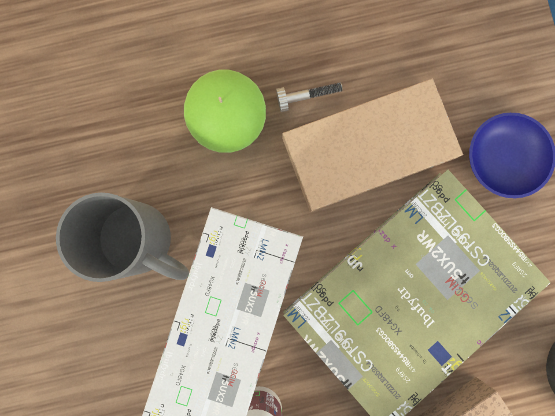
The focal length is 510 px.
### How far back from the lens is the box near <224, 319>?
325 mm

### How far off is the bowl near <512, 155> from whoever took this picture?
528 mm

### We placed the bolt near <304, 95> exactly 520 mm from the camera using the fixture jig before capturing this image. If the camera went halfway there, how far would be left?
260 mm

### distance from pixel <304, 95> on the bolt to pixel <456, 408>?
335 mm

